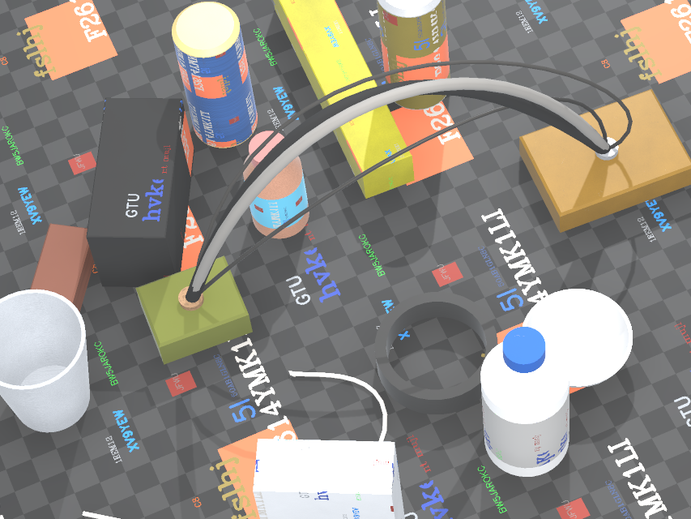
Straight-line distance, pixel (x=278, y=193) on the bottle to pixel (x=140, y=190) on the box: 0.11 meters.
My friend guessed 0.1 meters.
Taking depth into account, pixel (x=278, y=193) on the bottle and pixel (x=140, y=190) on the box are 0.11 meters apart.
